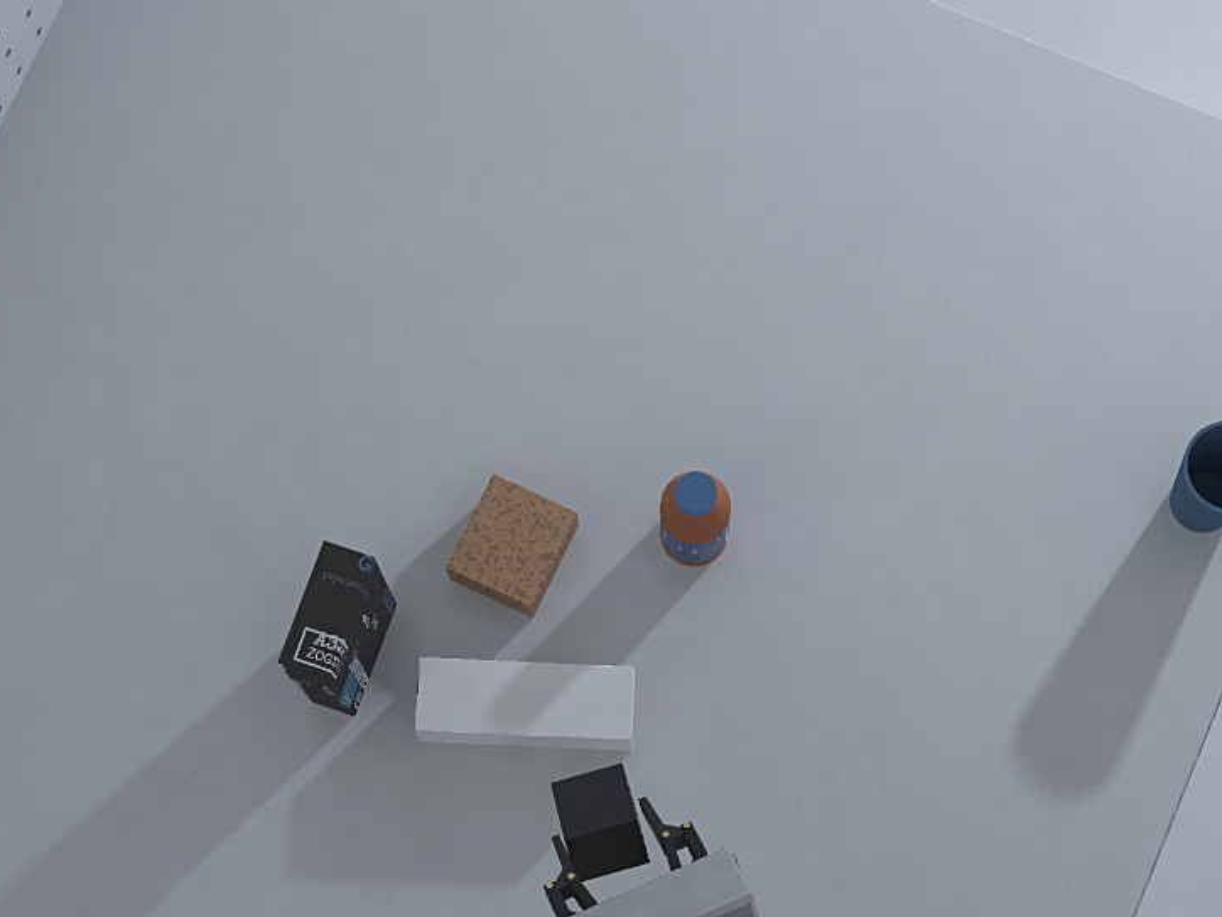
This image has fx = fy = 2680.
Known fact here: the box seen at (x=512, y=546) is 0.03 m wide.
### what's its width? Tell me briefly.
The width across the box seen at (x=512, y=546) works out to 0.03 m.

